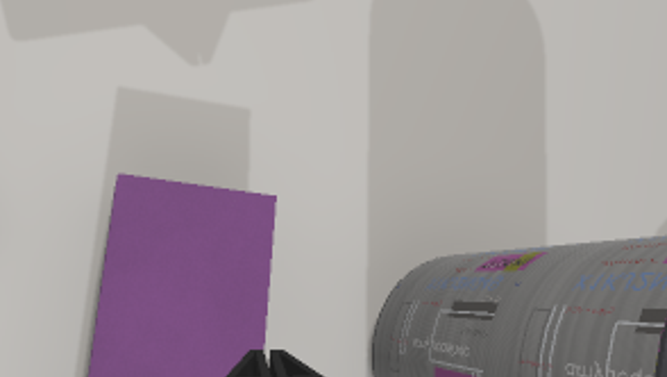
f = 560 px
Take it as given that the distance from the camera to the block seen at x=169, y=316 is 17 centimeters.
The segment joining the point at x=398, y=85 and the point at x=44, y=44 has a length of 16 centimeters.
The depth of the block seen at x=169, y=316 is 17 centimeters.
